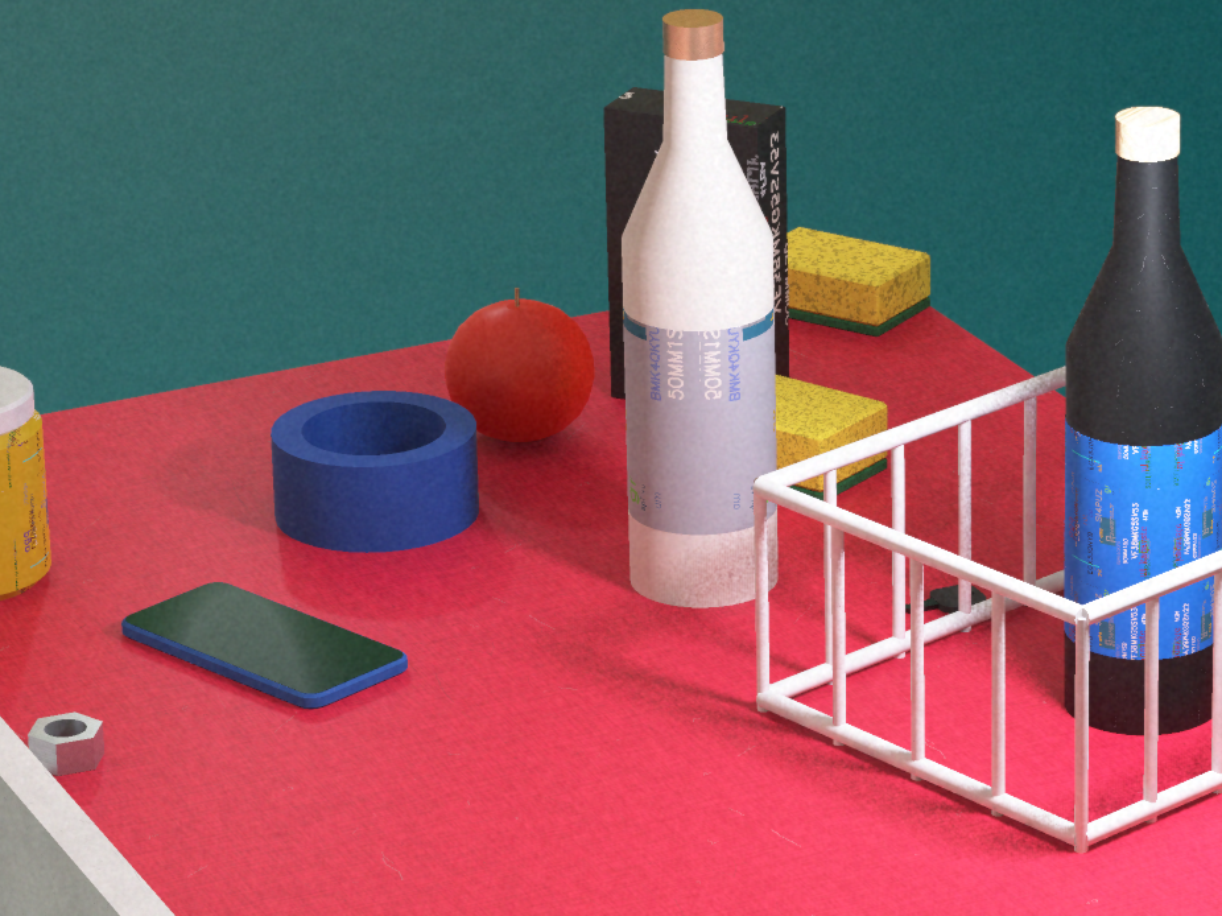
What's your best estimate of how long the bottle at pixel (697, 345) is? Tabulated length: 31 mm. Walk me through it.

31 mm can't be right, so I'll go by the picture.
Distance from the camera ≈ 289.6 cm
Opposite edges: (692, 9), (704, 606)
Size in the image = √((704 − 692)² + (606 − 9)²) = 597 px
Focal length ≈ 5790 px
Actual size = distance from the camera × size in the image ÷ focal length = 289.6 × 597 ÷ 5790 = 29.9 cm
